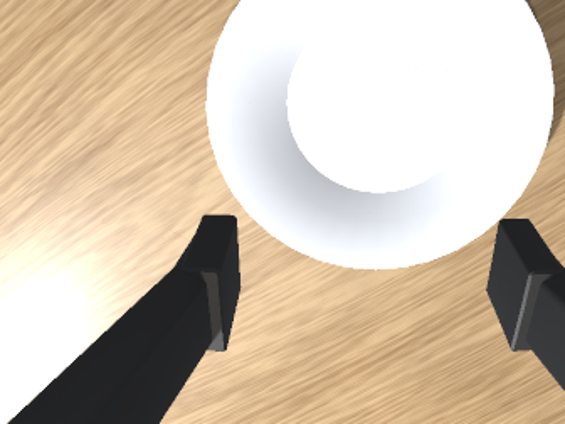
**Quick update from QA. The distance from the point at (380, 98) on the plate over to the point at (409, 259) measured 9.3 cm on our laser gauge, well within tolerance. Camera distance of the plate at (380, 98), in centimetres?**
29

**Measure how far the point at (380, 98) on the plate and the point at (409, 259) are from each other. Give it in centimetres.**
9.3

